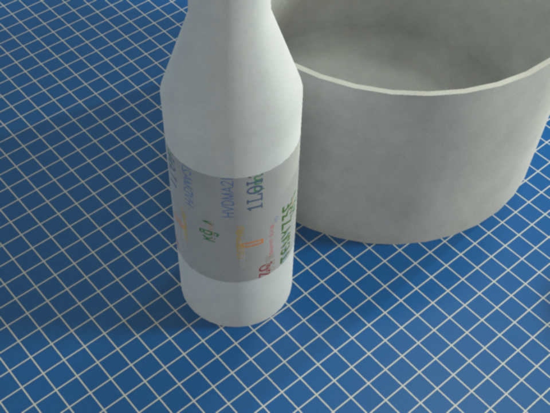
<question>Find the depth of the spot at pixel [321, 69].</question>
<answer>57.3 centimeters</answer>
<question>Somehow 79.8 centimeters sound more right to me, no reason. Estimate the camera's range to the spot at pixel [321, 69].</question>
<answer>57.3 centimeters</answer>
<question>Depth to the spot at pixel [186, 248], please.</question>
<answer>41.3 centimeters</answer>
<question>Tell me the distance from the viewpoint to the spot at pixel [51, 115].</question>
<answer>54.6 centimeters</answer>
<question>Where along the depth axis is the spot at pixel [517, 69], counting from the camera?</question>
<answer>54.9 centimeters</answer>
